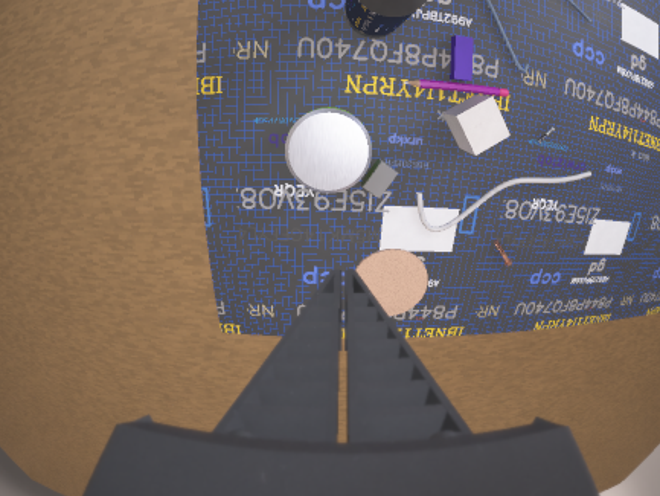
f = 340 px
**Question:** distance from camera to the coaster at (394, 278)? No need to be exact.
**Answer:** 41 centimeters

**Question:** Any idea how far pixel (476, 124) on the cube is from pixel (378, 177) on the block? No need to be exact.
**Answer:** 11 centimeters

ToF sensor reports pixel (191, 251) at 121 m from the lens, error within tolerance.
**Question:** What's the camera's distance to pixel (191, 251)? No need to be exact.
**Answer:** I think there's been a mix-up: it looks like 121 centimeters, not 121 m.

